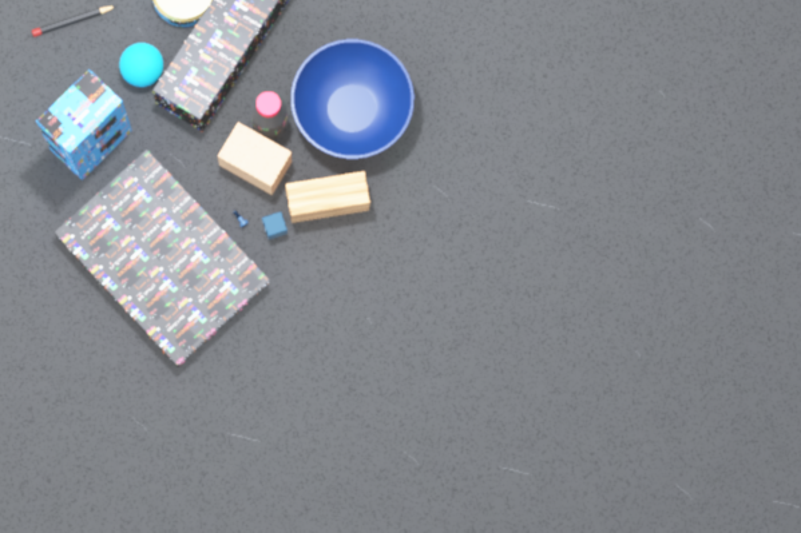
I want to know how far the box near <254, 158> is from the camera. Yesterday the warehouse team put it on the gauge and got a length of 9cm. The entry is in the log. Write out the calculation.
True span = 9.0 cm, as given
Edge pixels: (227, 142), (283, 174)
Apparent span = sqrt((283 - 227)**2 + (174 - 142)**2) = 64 px
Focal length ~ 2330 px
Depth = focal length * true span / apparent span = 2330 * 9.0 / 64 = 327.7 cm
